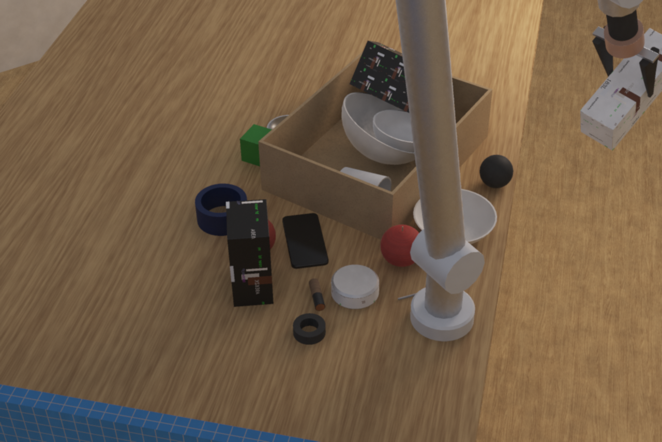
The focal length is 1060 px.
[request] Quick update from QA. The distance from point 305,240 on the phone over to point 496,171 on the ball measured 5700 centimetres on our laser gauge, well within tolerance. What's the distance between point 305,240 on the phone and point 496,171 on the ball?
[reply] About 40 centimetres, going by the photo. Is 5700 centimetres a typo?
